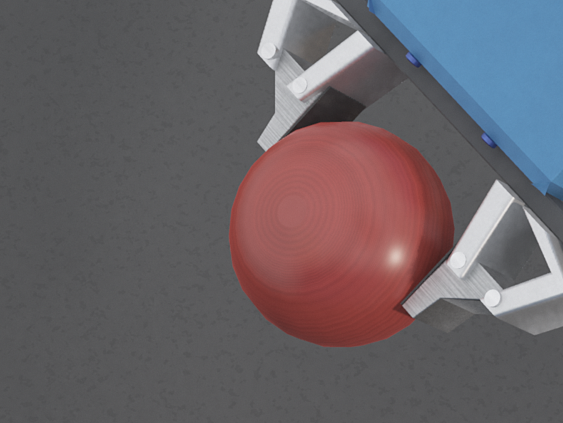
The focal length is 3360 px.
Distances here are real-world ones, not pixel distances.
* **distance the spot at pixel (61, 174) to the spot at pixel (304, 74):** 156 millimeters.
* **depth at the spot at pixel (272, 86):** 1081 millimeters.
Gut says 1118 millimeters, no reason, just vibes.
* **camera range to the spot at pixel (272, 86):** 1081 millimeters.
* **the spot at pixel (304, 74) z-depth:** 926 millimeters.
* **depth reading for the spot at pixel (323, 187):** 893 millimeters.
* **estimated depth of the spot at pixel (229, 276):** 1036 millimeters.
